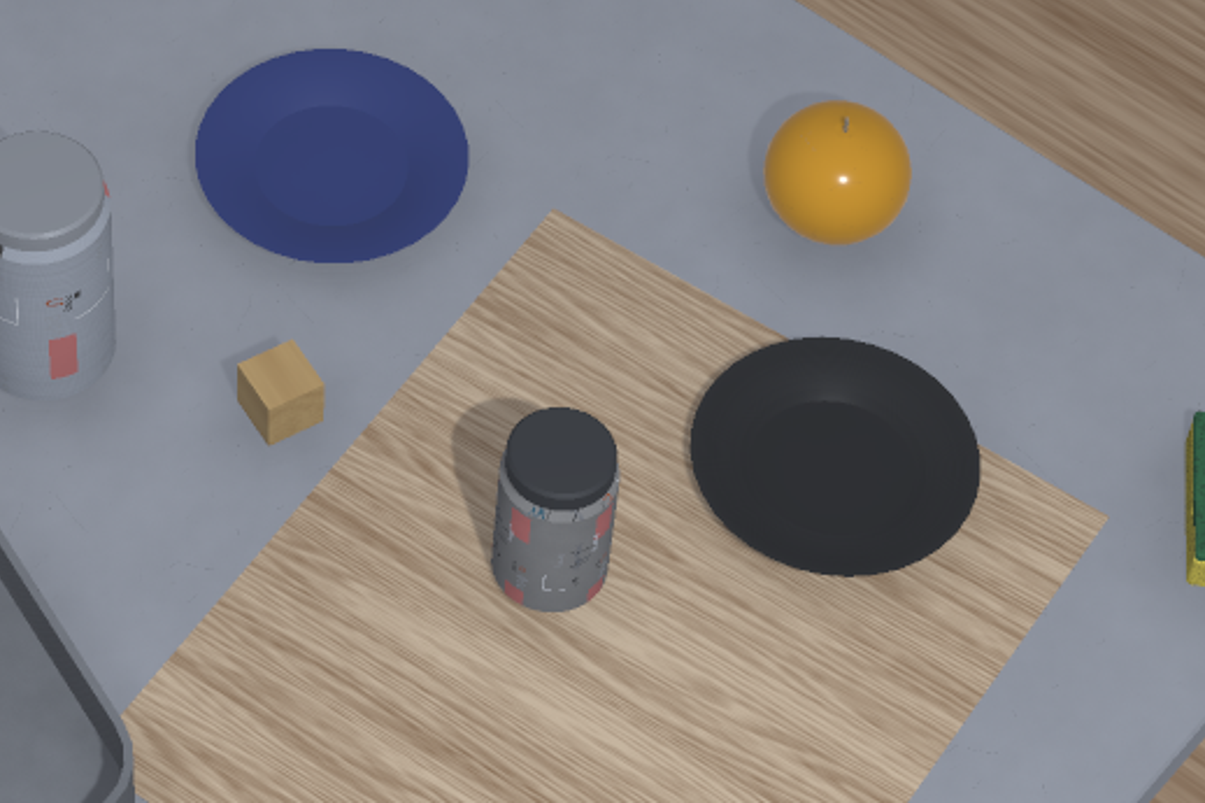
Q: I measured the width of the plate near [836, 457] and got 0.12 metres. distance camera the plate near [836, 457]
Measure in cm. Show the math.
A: Real span ≈ 12.0 cm (given)
Edge pixels: (692, 457), (978, 457)
Span in the image = 978 - 692 = 286 px
Focal length ≈ 4070 px
Depth = focal length · real span / span in the image = 4070 · 12.0 / 286 = 170.8 cm
